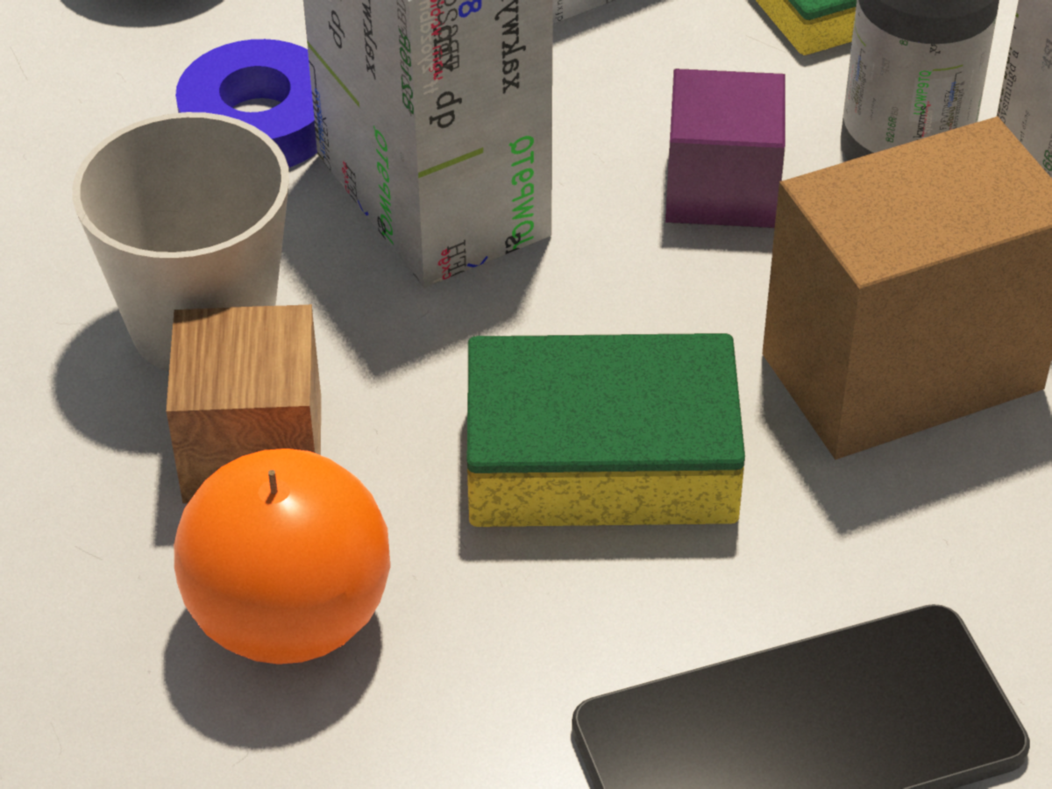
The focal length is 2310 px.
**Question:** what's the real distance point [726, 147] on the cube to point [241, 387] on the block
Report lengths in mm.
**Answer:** Roughly 237 millimeters.

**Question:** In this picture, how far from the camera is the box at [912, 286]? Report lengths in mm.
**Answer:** Roughly 848 millimeters.

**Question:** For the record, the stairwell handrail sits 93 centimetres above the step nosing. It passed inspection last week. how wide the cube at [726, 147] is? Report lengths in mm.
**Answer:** Roughly 48 millimeters.

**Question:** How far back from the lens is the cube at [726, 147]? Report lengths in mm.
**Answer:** Roughly 963 millimeters.

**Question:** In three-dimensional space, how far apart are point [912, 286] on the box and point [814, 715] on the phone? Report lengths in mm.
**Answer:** Roughly 161 millimeters.

